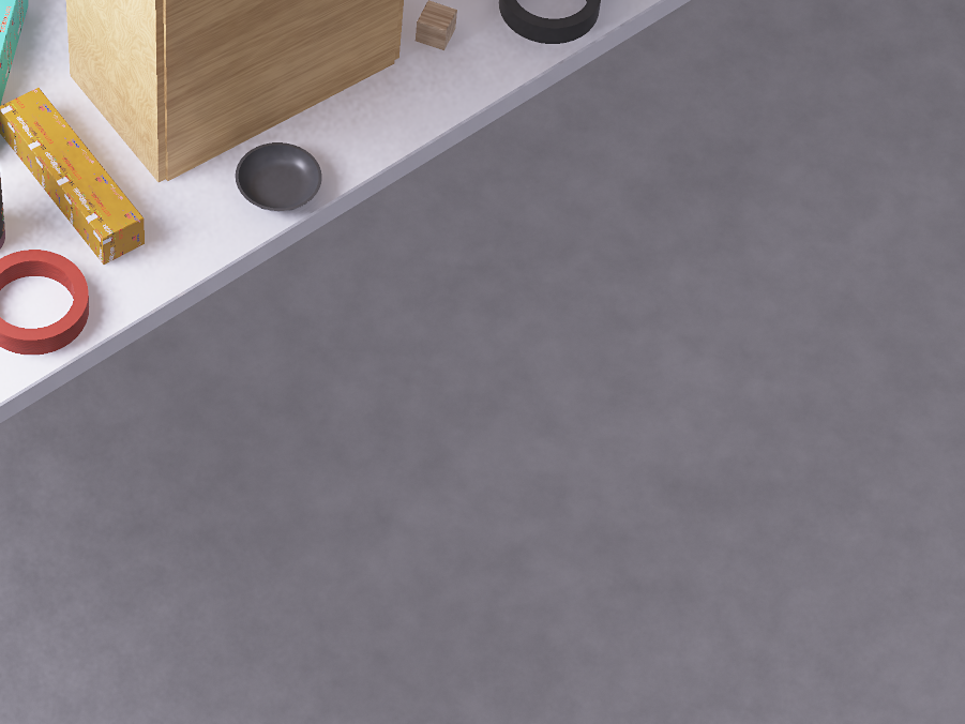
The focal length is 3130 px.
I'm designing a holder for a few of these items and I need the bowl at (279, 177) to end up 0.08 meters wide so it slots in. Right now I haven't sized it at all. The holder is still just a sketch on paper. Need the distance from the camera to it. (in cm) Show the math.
Physical span ~ 8.1 cm
Edges: (236, 177), (321, 177)
Span in pixels = 321 - 236 = 85 px
Distance from the camera = focal length * physical span / span in pixels = 3130 * 8.1 / 85 = 298.3 cm
